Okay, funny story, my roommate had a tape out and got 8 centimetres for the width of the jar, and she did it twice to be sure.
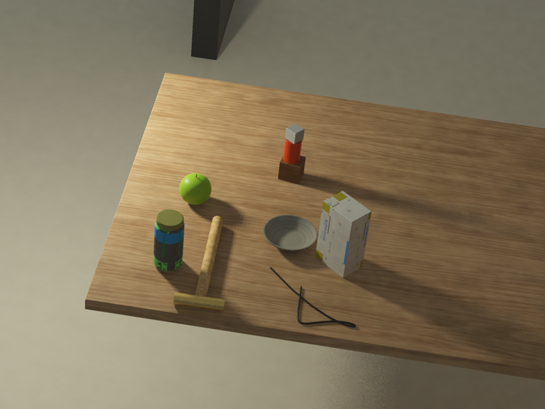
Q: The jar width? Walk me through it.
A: Actual size = 8.0 cm (given)
Answer: 8.0 cm
